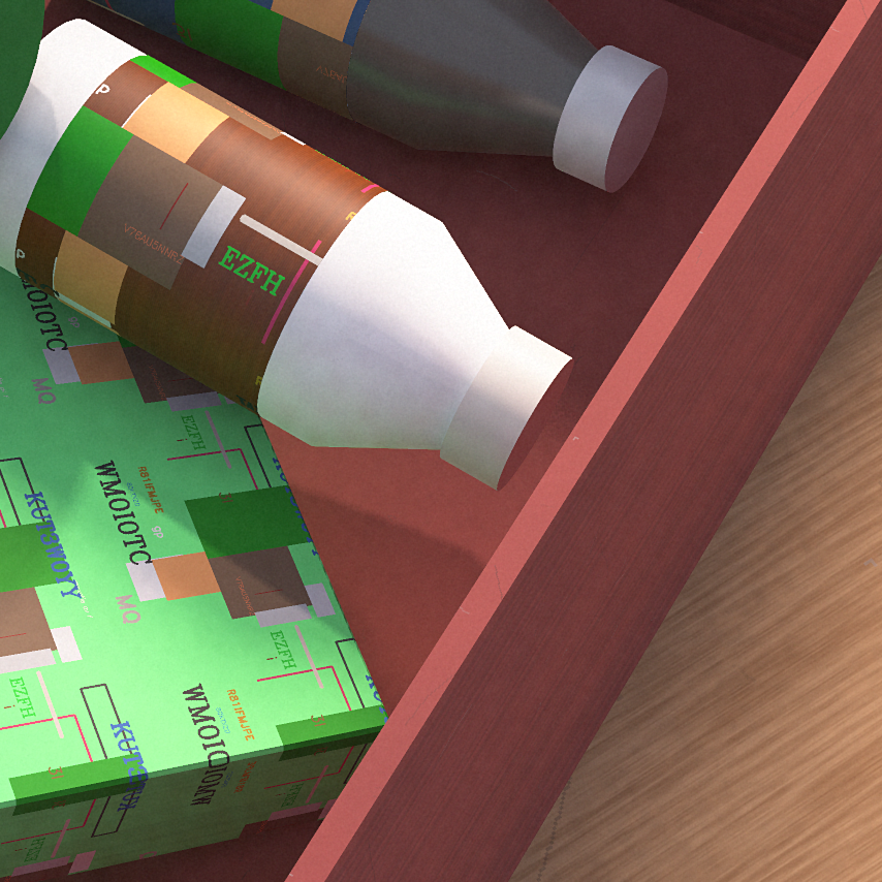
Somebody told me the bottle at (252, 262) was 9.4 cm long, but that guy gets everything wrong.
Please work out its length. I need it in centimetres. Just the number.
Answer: 11.8
